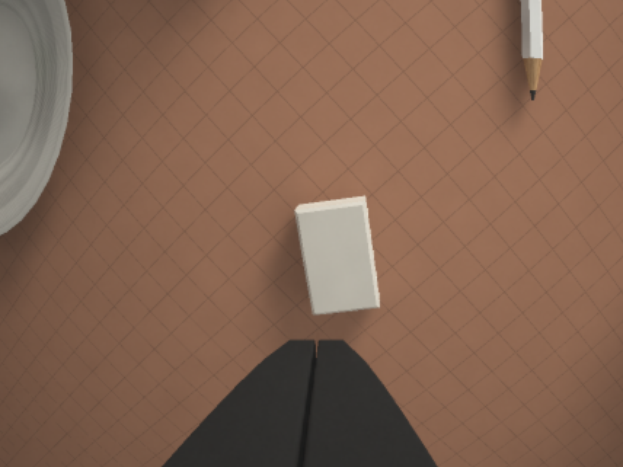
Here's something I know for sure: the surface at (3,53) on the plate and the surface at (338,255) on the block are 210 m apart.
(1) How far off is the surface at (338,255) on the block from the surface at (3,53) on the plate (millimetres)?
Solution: I think there's been a mix-up: it looks like 210 mm, not 210 m.
